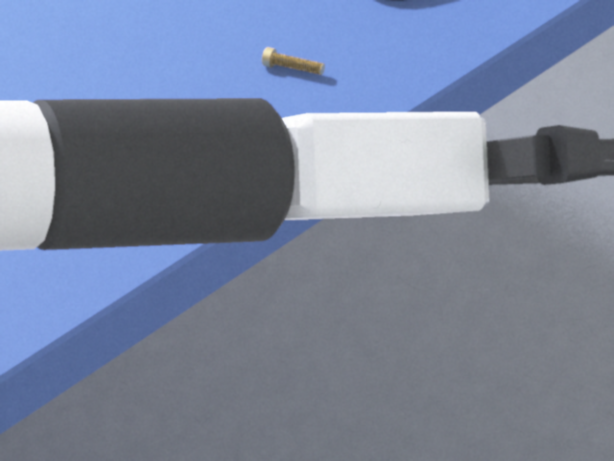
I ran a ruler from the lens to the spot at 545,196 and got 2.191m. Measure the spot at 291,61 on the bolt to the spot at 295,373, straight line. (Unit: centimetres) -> about 108.4 centimetres
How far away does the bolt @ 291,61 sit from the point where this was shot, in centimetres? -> about 93.7 centimetres
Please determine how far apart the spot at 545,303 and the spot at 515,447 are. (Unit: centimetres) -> about 20.6 centimetres
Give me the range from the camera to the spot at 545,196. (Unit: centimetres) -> 219.1 centimetres
